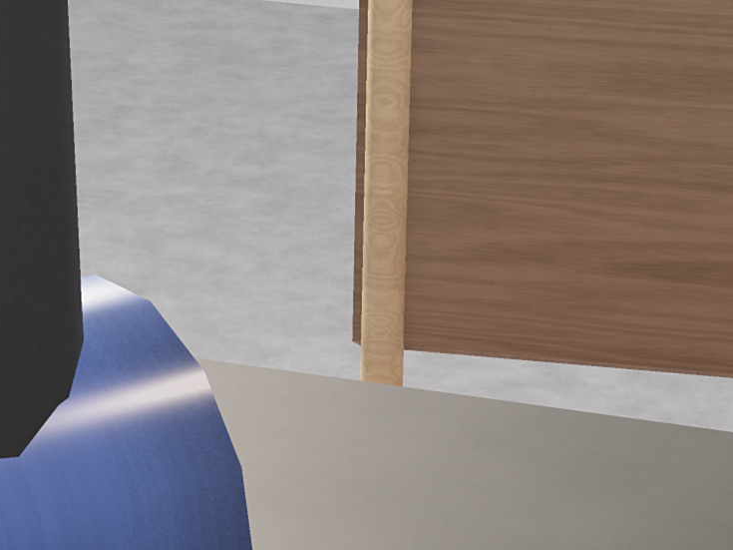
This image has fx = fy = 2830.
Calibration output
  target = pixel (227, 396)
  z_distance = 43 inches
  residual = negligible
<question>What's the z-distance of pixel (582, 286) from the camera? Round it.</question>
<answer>65 inches</answer>
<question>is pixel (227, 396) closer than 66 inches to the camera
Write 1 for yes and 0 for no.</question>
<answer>1</answer>
